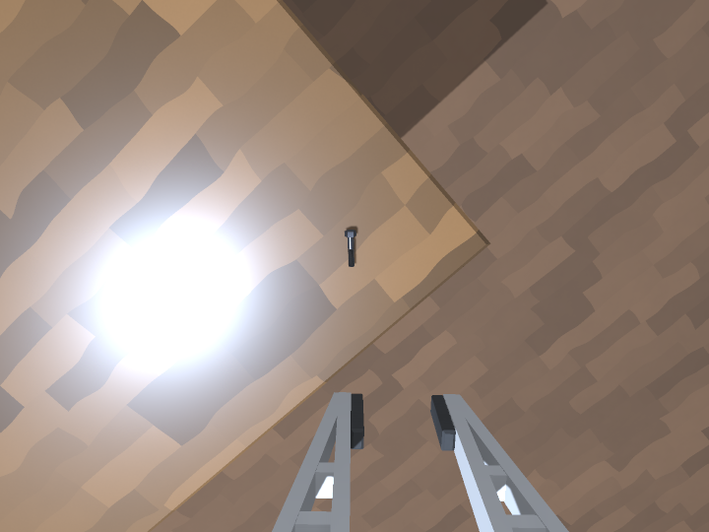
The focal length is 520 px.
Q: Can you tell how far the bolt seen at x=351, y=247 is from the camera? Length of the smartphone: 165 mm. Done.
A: 239 mm
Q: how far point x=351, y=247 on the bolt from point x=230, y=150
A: 68 mm
